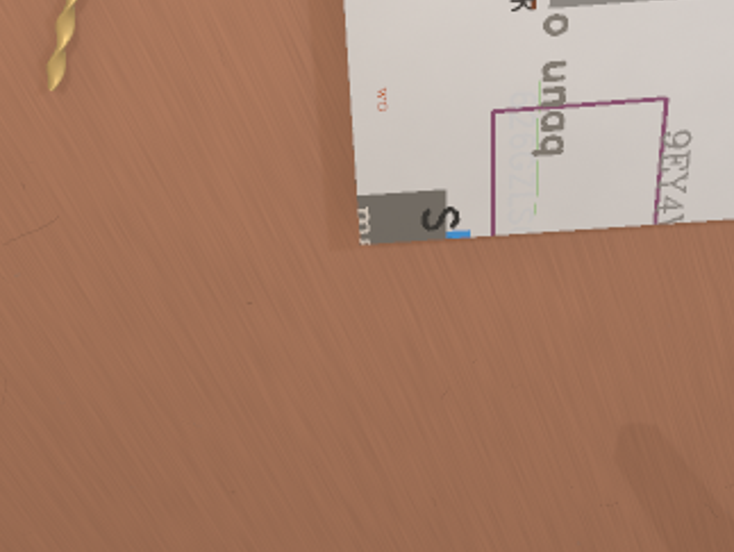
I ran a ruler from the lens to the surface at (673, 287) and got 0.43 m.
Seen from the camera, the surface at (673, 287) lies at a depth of 0.43 m.
